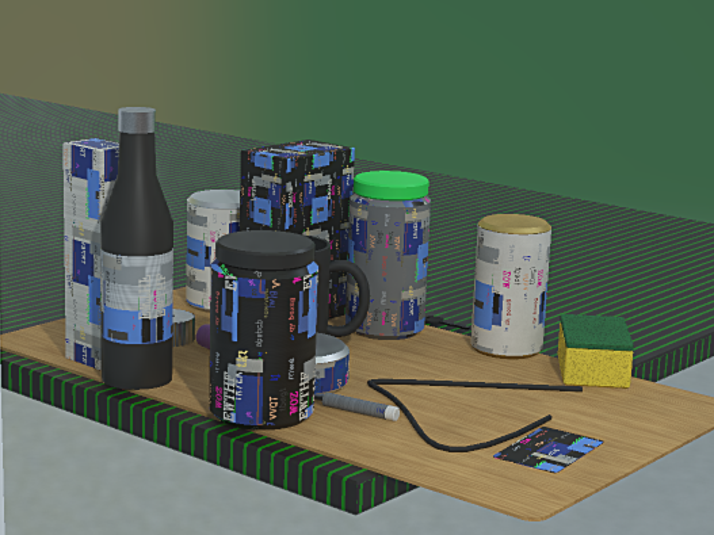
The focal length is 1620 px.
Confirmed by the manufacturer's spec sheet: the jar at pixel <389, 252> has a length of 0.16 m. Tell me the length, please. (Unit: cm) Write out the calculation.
True span = 16.0 cm (your figure)
So the length is 16.0 cm.
